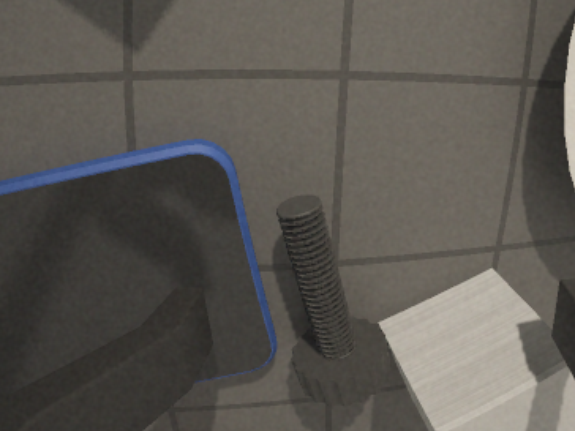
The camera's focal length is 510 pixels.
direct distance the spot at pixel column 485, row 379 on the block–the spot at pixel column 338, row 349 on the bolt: 4.2 centimeters
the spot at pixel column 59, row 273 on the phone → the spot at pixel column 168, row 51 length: 6.7 centimeters
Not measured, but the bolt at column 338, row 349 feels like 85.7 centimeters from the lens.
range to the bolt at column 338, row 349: 14.1 centimeters
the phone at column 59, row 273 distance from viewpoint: 13.3 centimeters
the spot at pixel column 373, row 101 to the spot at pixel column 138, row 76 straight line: 6.3 centimeters
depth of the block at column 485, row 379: 12.4 centimeters
